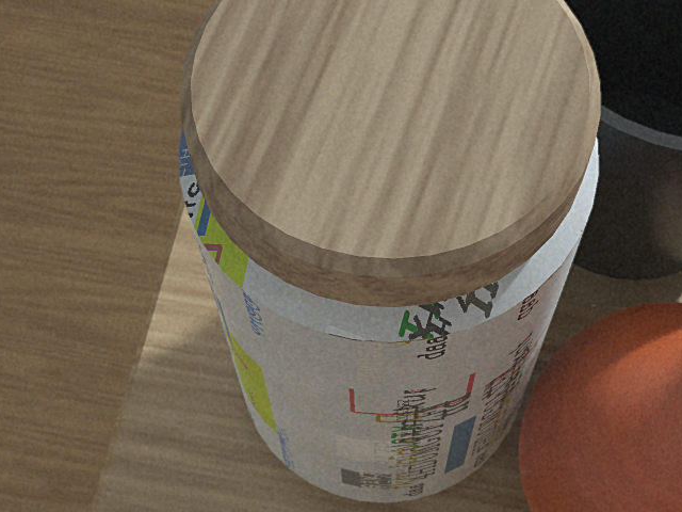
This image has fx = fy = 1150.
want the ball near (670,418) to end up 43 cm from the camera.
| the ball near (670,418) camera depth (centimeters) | 21.9 |
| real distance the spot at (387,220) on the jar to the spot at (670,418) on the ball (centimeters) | 8.5 |
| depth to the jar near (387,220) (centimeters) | 16.7 |
